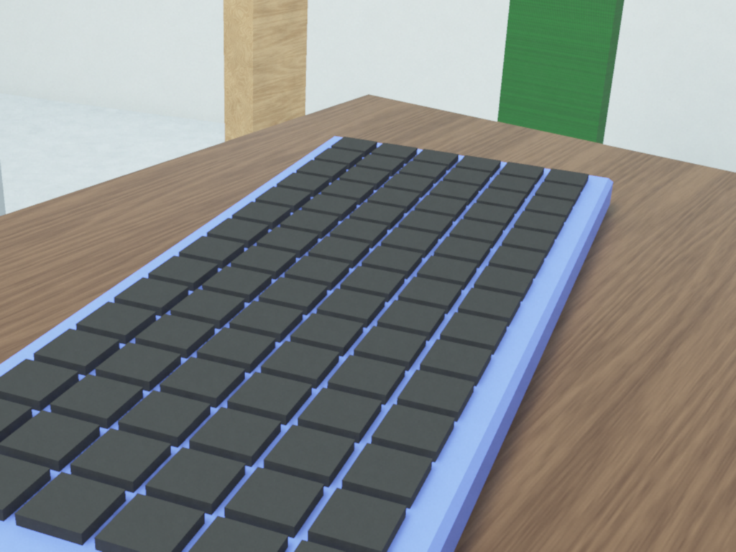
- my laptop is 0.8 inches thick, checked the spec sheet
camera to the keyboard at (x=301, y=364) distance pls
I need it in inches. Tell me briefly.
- I'd estimate 11 inches.
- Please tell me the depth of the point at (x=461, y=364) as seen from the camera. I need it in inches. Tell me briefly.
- 11 inches or so.
